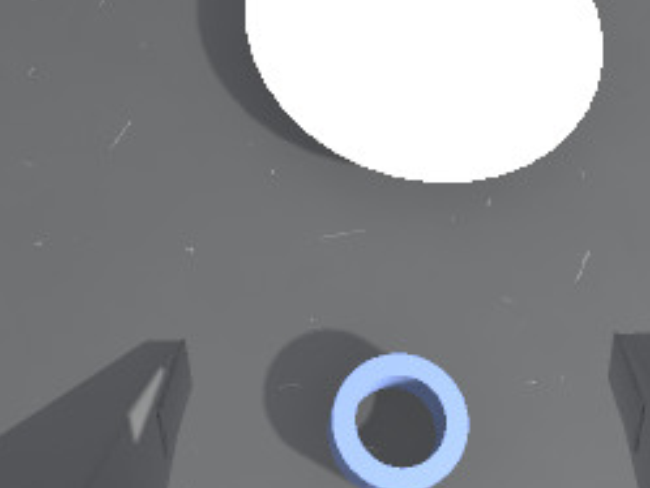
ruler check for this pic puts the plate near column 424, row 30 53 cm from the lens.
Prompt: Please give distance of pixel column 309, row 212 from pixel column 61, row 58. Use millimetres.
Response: Straight line: 167 mm.

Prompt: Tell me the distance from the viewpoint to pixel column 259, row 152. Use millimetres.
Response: 495 mm from the camera.

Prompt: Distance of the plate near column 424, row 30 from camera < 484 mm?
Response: No

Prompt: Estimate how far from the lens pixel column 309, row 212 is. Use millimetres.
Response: That's 484 mm.

